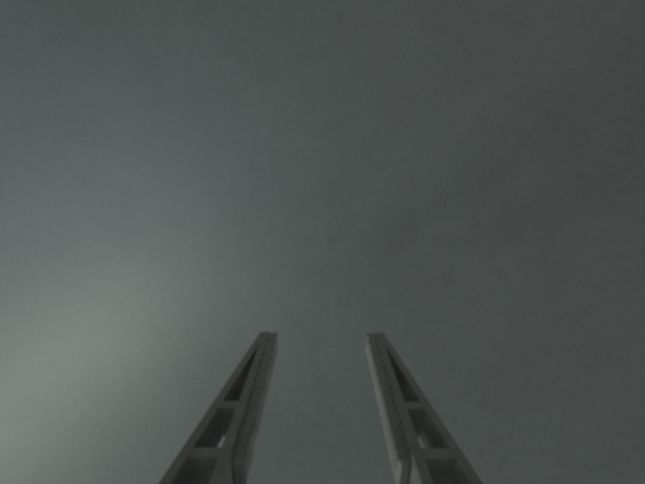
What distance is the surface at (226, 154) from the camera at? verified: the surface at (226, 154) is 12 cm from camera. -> 12 cm.
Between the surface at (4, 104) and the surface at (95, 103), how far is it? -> 3.7 cm.
